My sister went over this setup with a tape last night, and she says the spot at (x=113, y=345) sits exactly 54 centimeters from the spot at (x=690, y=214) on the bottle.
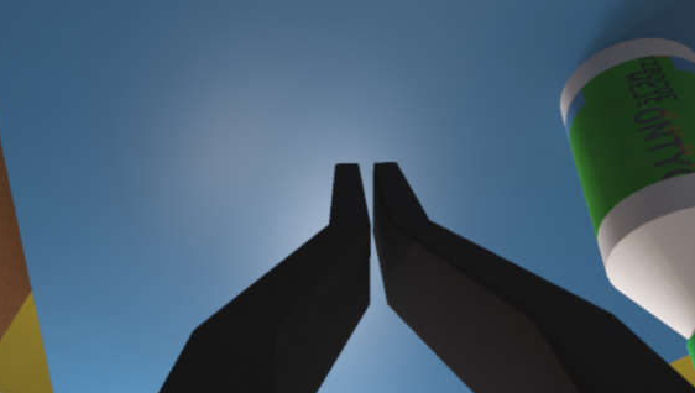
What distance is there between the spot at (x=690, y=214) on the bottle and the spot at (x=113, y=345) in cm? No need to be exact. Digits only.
54

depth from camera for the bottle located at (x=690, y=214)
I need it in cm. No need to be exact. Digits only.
16

